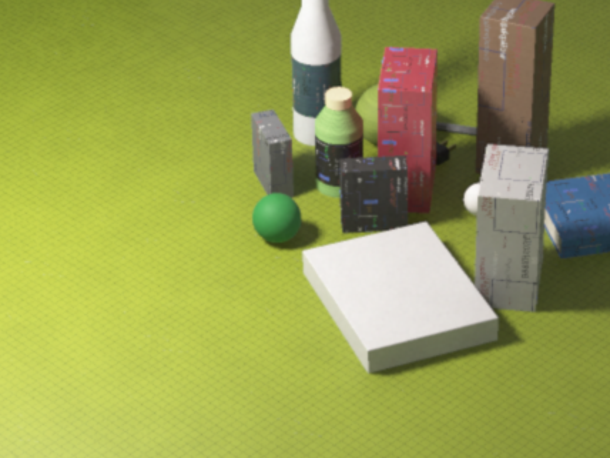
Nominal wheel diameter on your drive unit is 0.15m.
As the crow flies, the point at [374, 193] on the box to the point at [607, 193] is 0.28m.
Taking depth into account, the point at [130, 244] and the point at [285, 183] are 0.2m apart.
